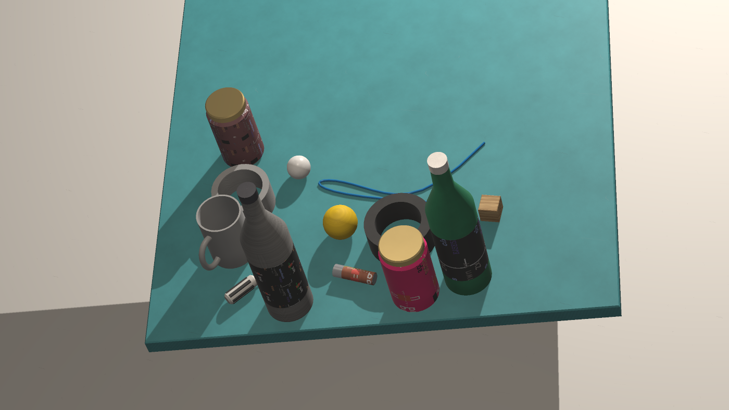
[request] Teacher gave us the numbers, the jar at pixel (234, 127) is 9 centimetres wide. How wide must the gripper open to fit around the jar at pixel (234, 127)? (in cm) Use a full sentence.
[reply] Measured across, the jar at pixel (234, 127) comes to 9 centimetres.
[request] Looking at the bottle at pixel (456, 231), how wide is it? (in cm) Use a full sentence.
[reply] Edge to edge, the bottle at pixel (456, 231) spans 9 centimetres.
